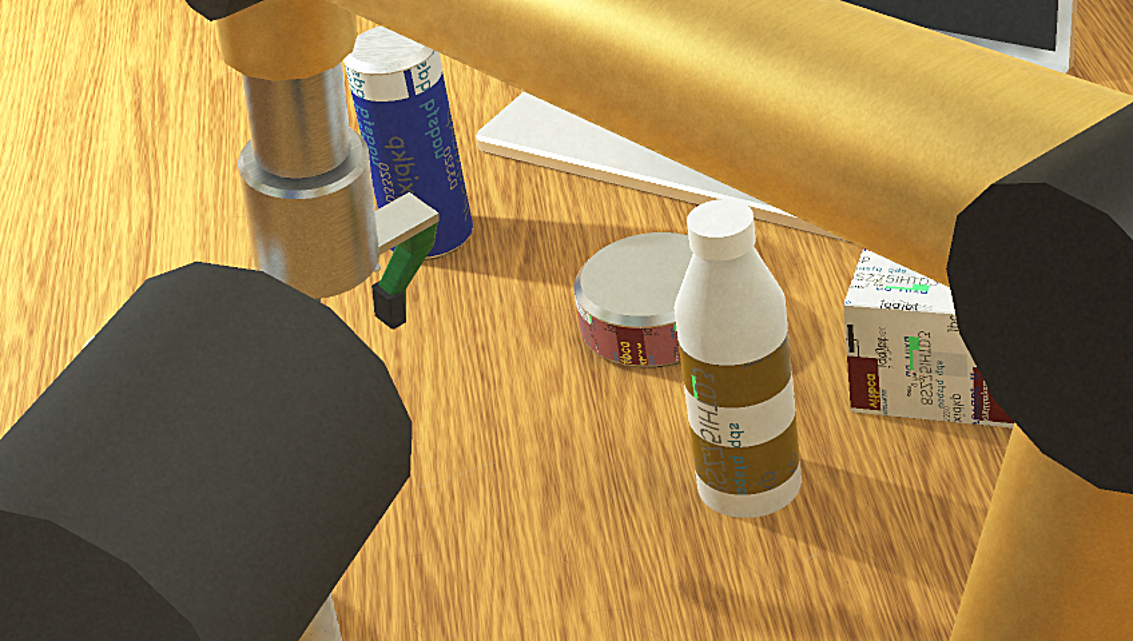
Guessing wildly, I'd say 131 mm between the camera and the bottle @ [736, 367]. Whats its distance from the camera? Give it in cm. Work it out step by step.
Actual size ≈ 5.1 cm
Endpoints: (681, 364), (790, 353)
Size in the image = √((790 - 681)² + (364 - 353)²) = 110 px
Focal length ≈ 2060 px
Depth = focal length · actual size / size in the image = 2060 · 5.1 / 110 = 95.5 cm
